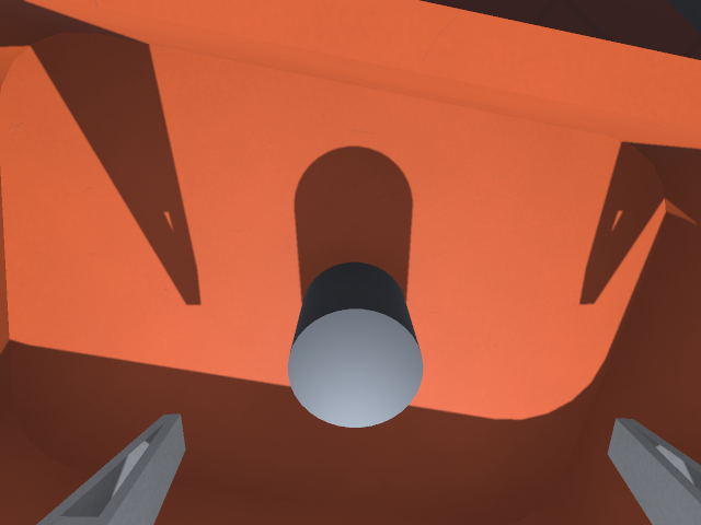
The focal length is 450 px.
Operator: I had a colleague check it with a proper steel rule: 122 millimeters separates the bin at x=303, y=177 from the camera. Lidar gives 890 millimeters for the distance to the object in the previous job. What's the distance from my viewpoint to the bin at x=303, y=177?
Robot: 122 millimeters.
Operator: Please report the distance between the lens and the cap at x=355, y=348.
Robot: Approximately 101 millimeters.
